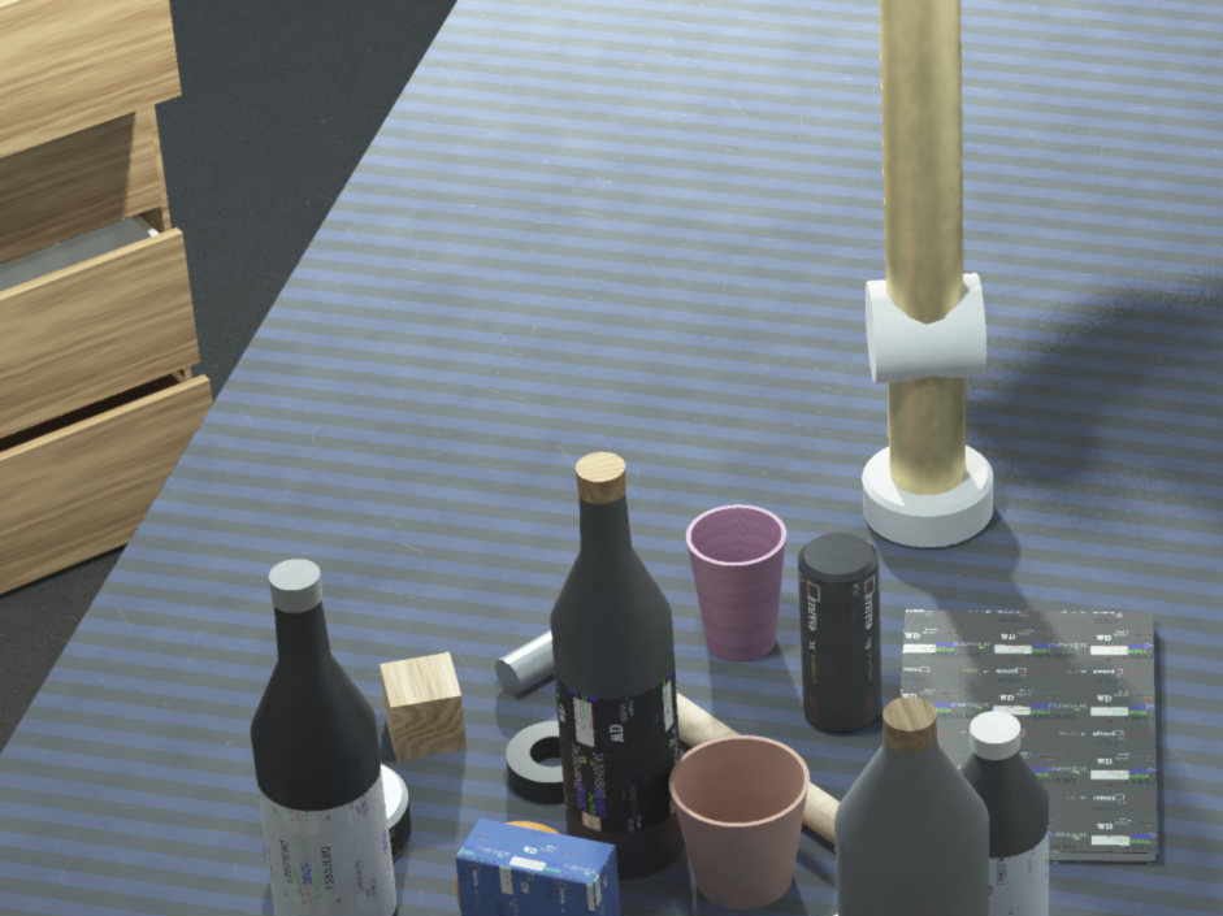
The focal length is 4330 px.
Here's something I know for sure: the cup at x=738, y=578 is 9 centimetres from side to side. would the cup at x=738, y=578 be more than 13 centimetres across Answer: No
